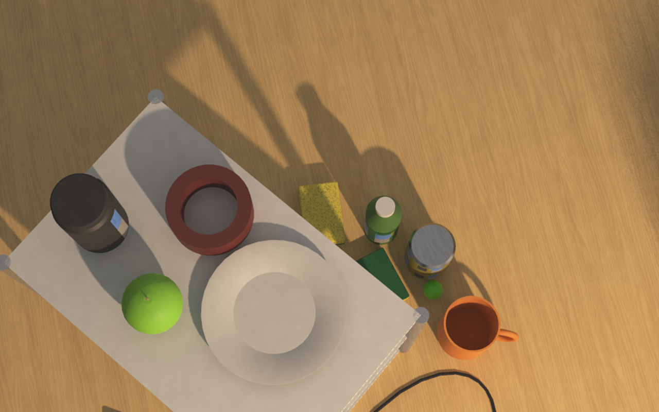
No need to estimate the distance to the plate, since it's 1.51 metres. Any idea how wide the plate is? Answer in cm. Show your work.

Depth = 151.0 cm (as stated)
Opposite edges: (201, 312), (346, 312)
Span in pixels = 346 − 201 = 145 px
Focal length ≈ 1140 px
Physical span = depth × span in pixels / focal length = 151.0 × 145 / 1140 = 19.2 cm
